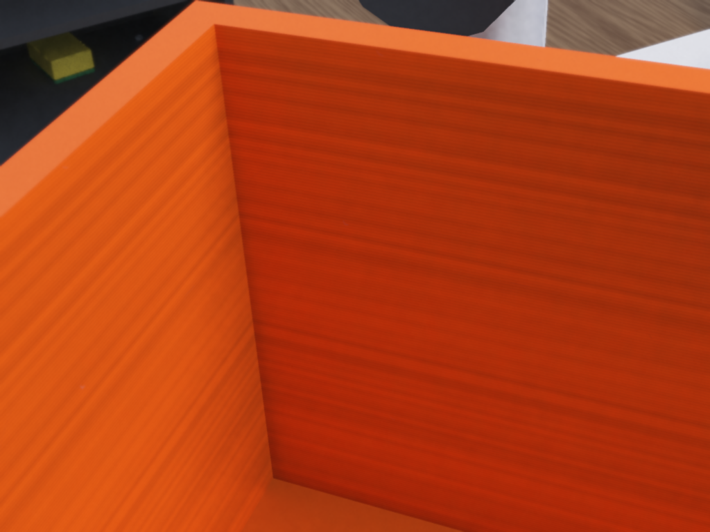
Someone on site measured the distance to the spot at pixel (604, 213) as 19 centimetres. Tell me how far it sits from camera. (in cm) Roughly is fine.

19

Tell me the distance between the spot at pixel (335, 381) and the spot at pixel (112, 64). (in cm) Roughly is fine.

153

